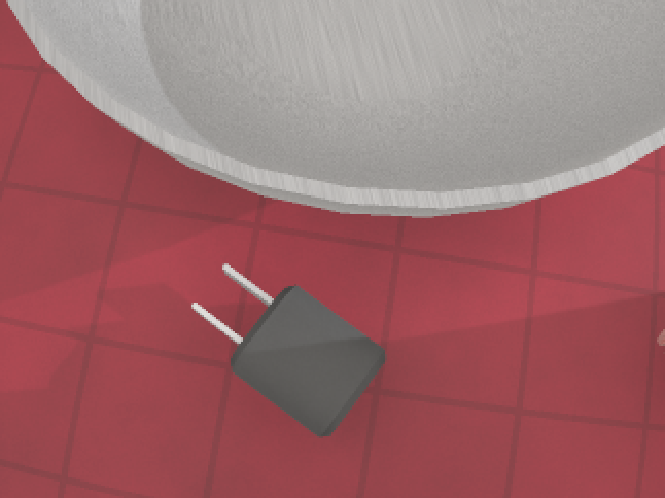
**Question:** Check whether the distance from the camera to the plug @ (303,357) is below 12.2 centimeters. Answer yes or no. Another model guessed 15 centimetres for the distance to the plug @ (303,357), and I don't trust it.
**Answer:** no

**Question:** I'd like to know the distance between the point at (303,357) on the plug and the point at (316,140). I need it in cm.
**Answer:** It comes to 5.9 centimeters.

